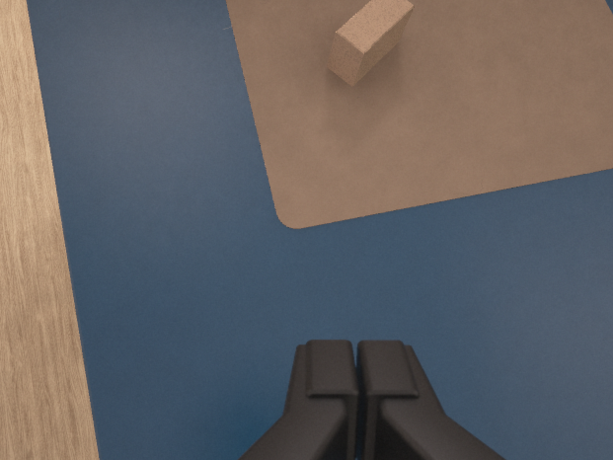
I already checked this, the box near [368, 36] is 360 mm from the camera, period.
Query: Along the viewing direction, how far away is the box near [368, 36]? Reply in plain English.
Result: That's 360 mm.
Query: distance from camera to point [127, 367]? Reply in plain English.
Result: The depth is 301 mm.
